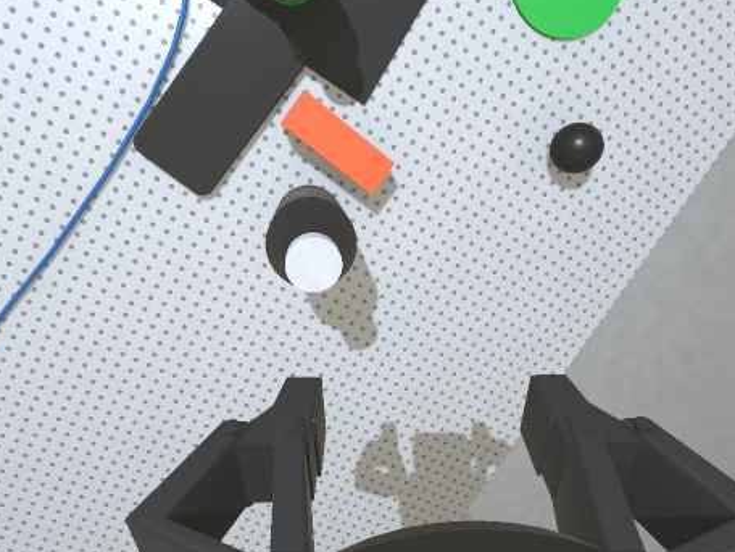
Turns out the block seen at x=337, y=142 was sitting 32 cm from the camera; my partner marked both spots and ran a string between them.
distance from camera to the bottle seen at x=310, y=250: 21.8 cm
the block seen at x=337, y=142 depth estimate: 32 cm
